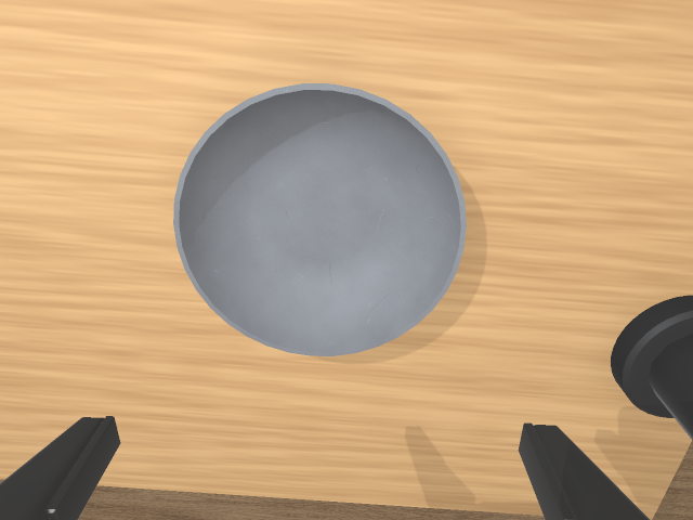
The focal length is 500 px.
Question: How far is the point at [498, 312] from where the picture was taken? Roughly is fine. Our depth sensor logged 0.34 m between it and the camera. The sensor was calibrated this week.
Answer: It's 0.34 m away.

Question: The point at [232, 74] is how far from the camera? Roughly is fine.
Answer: The depth is 0.28 m.

